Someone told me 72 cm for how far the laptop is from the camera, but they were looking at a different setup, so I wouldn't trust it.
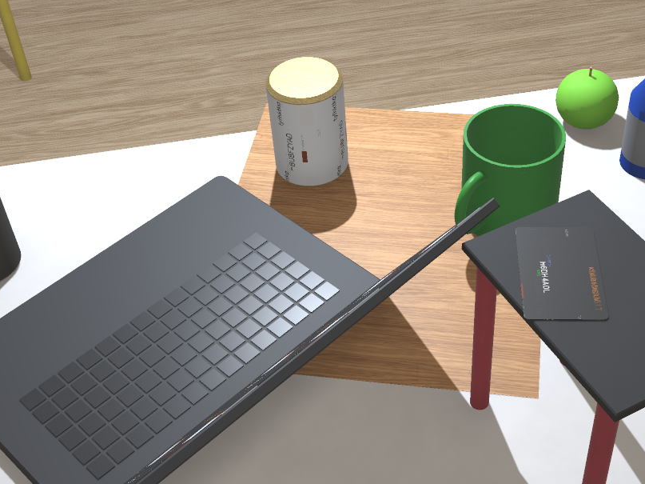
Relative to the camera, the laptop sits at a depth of 90 cm.
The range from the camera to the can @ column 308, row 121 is 99 cm.
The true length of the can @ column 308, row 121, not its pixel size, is 13 cm.
